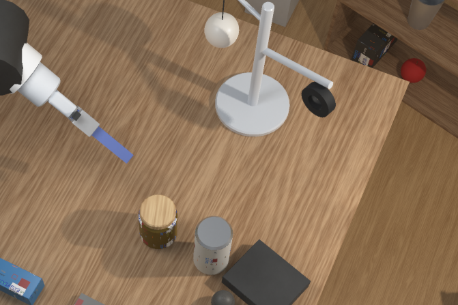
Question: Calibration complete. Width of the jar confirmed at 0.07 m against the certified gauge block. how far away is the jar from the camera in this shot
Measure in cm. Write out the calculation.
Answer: Actual size ≈ 7.0 cm (given)
Edge pixels: (138, 221), (177, 221)
Size in pixels = 177 - 138 = 39 px
Focal length ≈ 800 px
Distance from the camera = focal length * actual size / size in pixels = 800 * 7.0 / 39 = 143.6 cm
